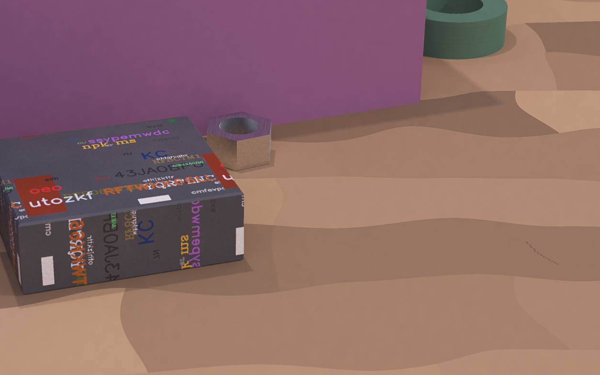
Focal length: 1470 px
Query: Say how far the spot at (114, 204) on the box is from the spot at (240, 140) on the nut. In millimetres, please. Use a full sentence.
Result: Measured in 3D, the distance from the spot at (114, 204) on the box to the spot at (240, 140) on the nut is 96 mm.
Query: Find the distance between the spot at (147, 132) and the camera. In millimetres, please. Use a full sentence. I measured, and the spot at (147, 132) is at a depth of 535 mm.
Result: The depth at the spot at (147, 132) is 535 mm.
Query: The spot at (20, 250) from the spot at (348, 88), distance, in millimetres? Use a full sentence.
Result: Going straight from the spot at (20, 250) to the spot at (348, 88) covers 189 mm.
